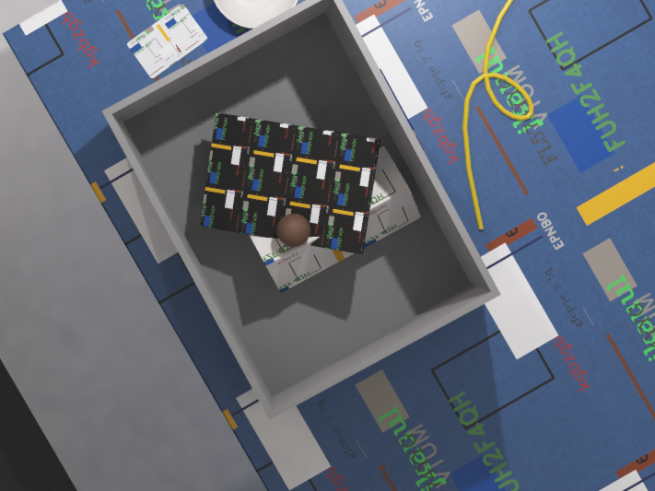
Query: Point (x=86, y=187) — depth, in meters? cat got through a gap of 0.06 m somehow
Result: About 3.31 m
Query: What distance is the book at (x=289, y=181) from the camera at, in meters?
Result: About 2.62 m
